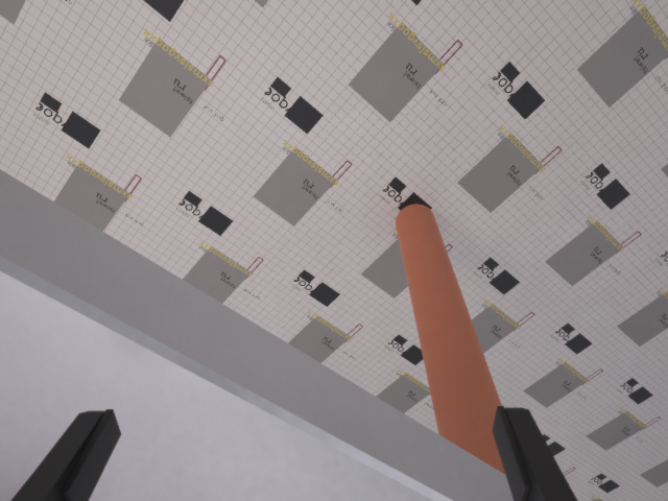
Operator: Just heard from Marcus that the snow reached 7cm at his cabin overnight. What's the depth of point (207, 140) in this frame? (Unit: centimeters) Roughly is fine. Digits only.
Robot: 102
